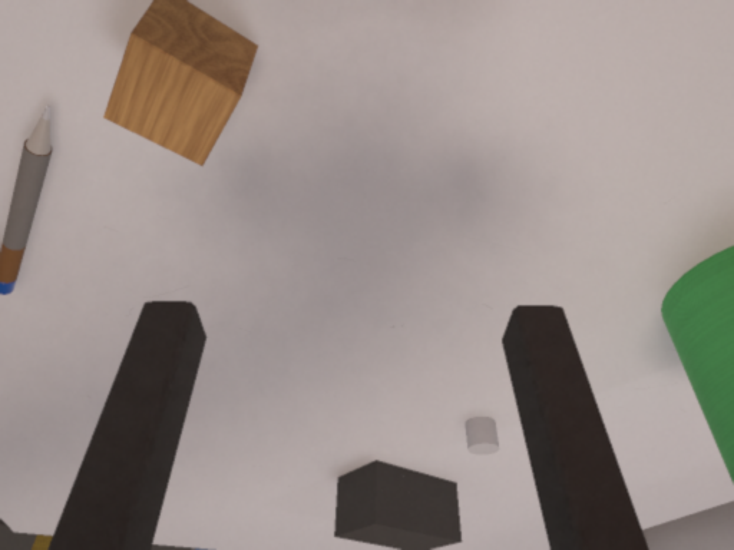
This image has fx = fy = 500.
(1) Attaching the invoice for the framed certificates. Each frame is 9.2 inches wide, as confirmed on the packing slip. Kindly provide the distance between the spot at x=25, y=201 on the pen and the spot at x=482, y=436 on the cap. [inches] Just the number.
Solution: 10.6
